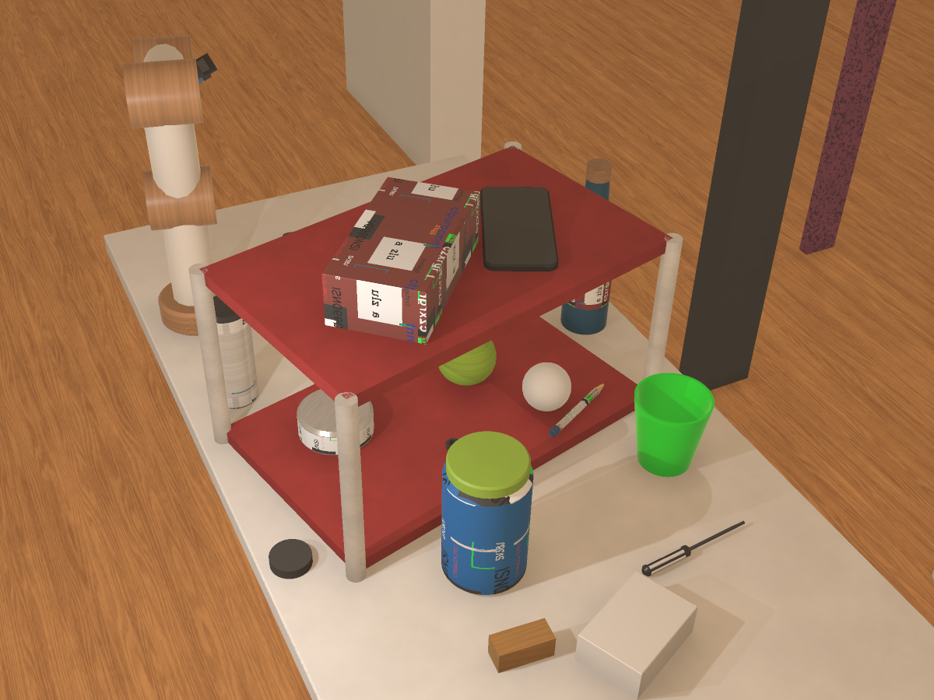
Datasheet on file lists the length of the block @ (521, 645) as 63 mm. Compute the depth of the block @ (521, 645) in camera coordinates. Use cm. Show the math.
Actual size = 6.3 cm (from the question)
Edges: (489, 655), (553, 635)
Apparent size = √((553 − 489)² + (655 − 635)²) = 67 px
Focal length ≈ 1170 px
Depth = focal length × actual size ÷ apparent size = 1170 × 6.3 ÷ 67 = 110.0 cm
